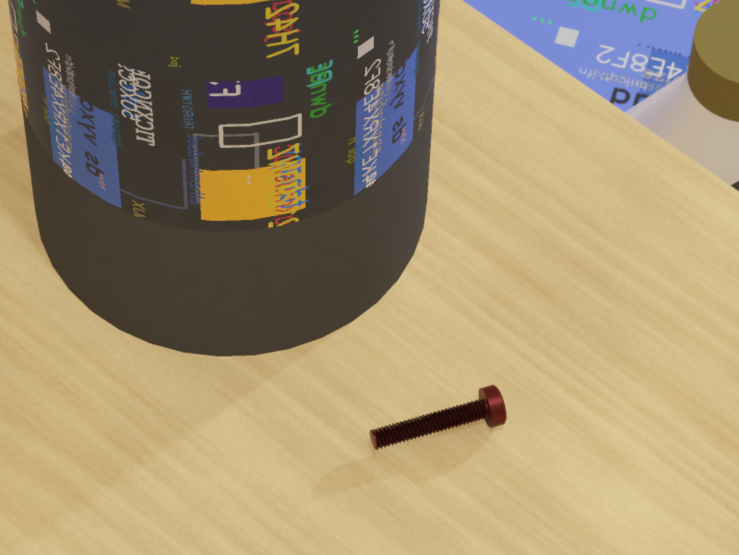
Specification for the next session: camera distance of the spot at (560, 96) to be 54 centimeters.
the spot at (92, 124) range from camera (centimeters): 48.7
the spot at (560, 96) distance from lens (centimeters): 57.1
